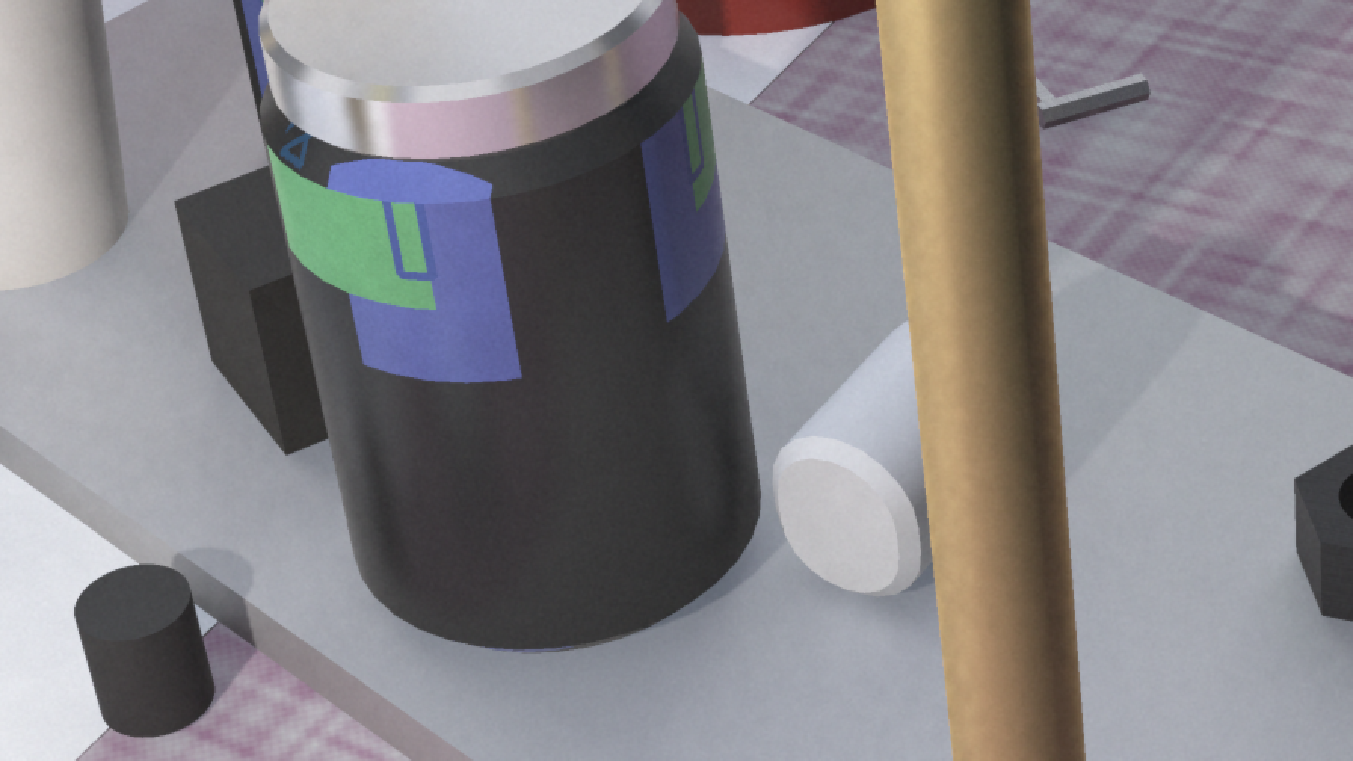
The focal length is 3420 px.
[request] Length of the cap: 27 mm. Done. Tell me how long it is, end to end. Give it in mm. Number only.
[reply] 27
